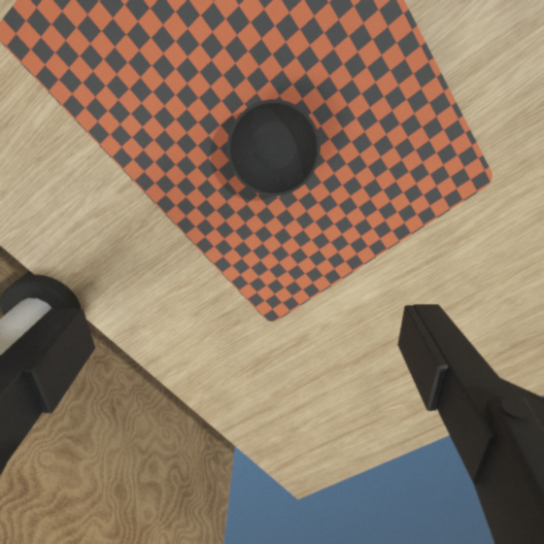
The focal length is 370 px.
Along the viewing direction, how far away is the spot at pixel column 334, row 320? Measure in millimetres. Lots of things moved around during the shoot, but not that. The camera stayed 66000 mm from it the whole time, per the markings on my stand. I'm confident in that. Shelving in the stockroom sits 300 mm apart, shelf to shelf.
I think there's been a mix-up: it looks like 480 mm, not 66000 mm.

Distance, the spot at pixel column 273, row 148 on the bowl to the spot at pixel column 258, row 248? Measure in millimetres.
About 115 mm

